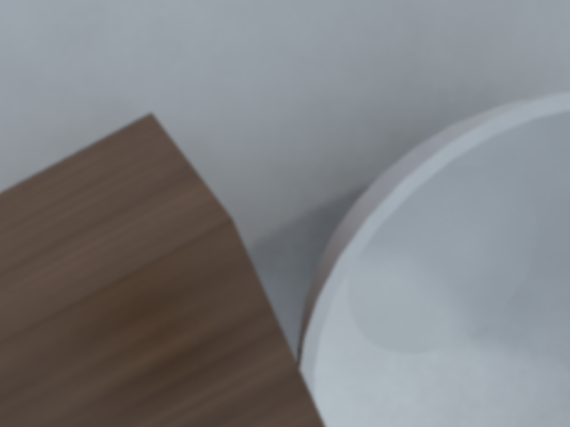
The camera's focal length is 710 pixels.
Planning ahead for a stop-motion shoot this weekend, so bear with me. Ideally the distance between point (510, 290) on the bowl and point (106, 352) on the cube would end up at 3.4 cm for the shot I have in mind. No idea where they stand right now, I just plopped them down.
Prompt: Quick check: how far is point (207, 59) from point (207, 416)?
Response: 6.5 cm

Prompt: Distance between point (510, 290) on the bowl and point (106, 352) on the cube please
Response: 11.7 cm

